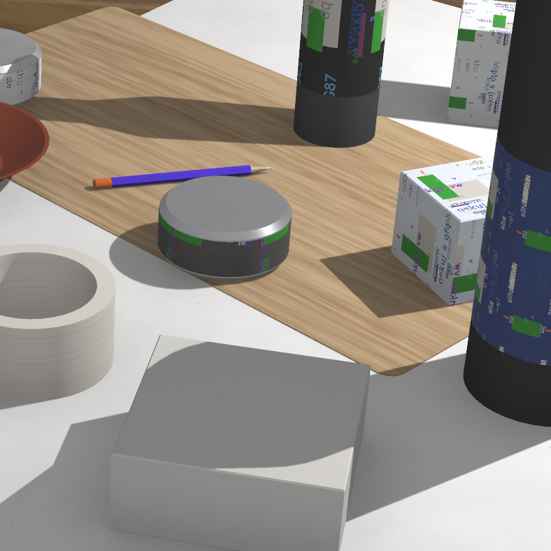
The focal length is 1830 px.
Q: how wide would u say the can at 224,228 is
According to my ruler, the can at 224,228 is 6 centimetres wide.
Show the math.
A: Physical size = 6.0 cm, as given
There's nothing to calculate: the width is 6.0 cm.
